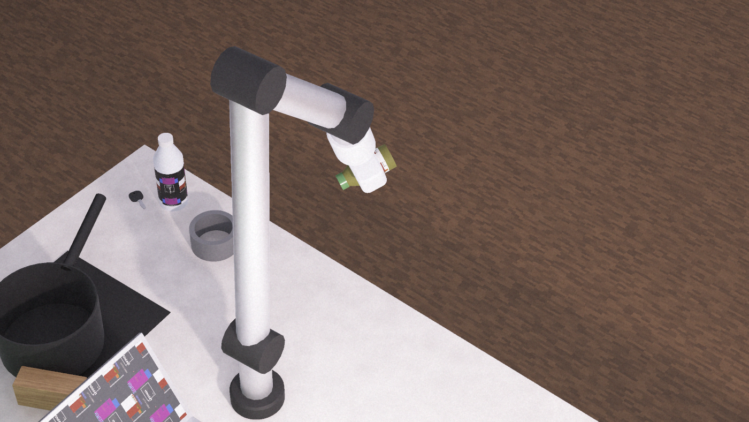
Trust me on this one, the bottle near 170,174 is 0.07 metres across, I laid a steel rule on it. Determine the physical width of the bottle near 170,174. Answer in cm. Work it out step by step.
Actual size ≈ 7.0 cm (your figure)
No estimate is needed, so the answer is 7.0 cm.
